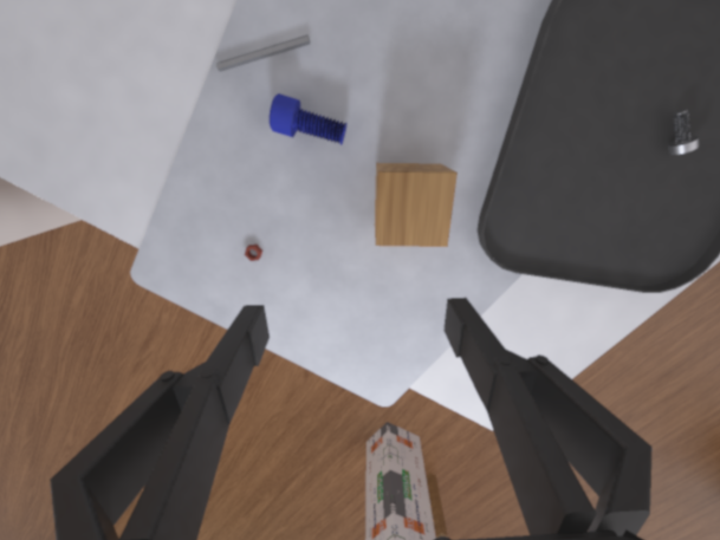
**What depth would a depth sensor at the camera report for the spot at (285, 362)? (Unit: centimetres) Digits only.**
138.2

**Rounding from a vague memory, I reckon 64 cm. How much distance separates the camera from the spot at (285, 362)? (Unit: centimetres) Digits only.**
138.2

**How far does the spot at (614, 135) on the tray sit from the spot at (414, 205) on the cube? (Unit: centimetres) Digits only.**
20.4

